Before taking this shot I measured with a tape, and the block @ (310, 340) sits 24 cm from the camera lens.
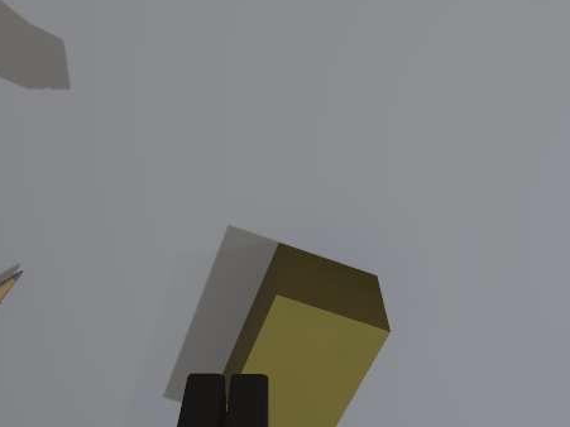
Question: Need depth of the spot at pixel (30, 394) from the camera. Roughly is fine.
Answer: The depth is 31 cm.

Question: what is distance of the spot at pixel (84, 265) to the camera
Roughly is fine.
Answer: Depth: 28 cm.

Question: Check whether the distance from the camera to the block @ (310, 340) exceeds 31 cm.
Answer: No

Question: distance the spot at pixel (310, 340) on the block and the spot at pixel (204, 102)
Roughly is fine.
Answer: It comes to 11 cm.

